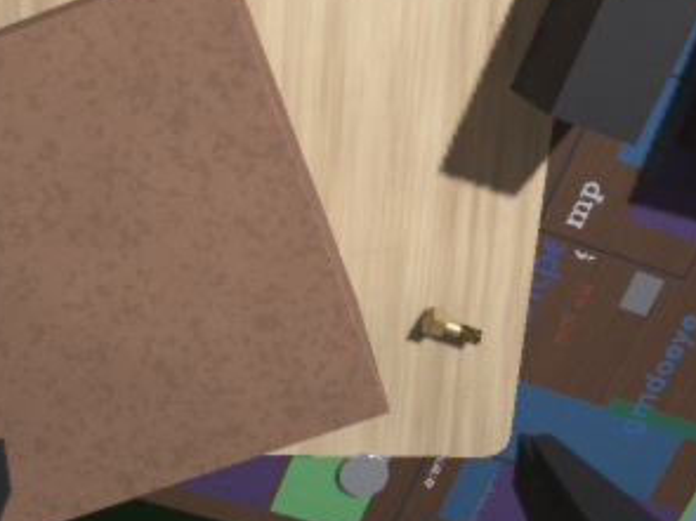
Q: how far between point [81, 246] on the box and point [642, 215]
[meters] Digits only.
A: 0.26
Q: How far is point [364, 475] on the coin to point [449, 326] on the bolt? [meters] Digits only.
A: 0.095
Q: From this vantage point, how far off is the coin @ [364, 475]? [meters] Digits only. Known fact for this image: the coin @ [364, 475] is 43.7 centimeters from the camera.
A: 0.437
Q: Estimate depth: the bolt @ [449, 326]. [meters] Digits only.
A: 0.399
